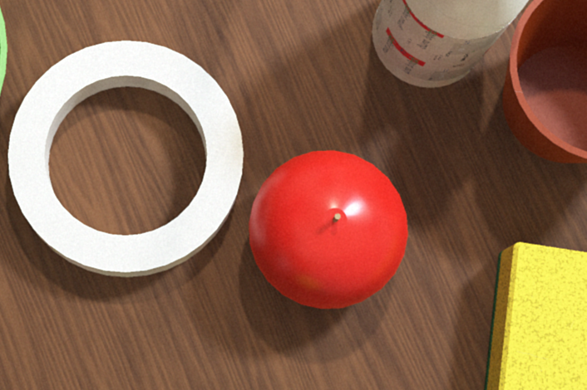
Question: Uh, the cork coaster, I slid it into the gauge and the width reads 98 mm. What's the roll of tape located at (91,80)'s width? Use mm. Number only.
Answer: 109

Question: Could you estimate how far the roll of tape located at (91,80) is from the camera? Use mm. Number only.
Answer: 712

